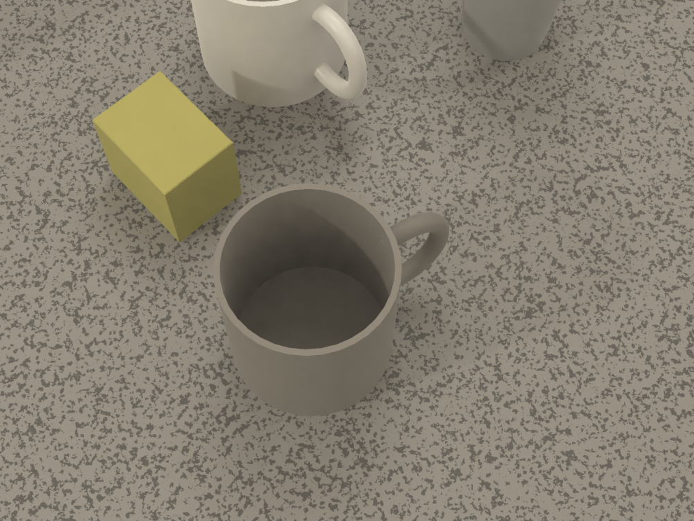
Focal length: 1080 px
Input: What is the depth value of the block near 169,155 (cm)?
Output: 55.5 centimetres
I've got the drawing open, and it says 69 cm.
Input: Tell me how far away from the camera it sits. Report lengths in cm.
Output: 69 centimetres
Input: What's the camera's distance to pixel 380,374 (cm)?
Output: 69.5 centimetres
